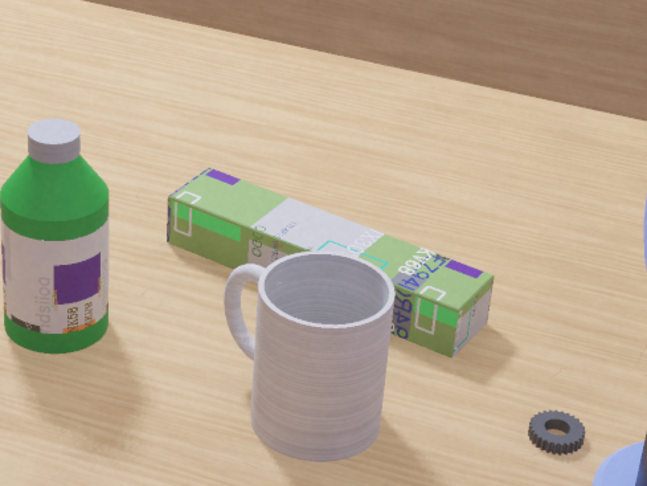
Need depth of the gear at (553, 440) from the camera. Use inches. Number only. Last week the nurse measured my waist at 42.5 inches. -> 39.2
